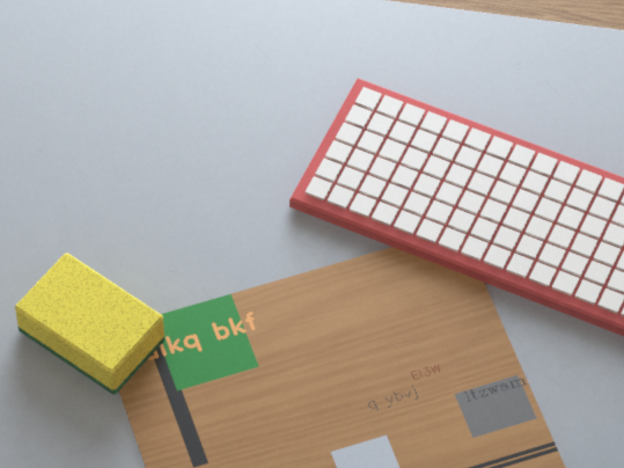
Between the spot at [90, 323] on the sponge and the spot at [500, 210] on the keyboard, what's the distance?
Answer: 34 cm
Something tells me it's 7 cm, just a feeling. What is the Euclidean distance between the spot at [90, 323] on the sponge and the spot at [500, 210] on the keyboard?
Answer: 34 cm
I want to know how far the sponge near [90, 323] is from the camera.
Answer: 231 cm
